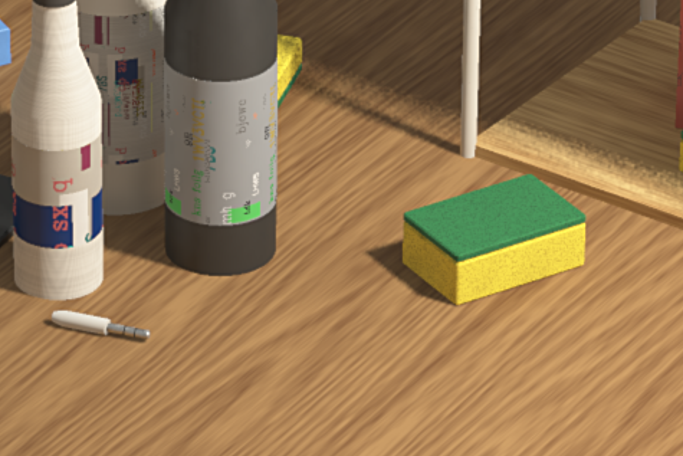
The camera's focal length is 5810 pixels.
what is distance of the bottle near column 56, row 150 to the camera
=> roughly 12.6 feet
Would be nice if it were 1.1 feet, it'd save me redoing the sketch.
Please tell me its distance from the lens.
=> roughly 12.6 feet
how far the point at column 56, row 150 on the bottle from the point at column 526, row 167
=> roughly 1.2 feet
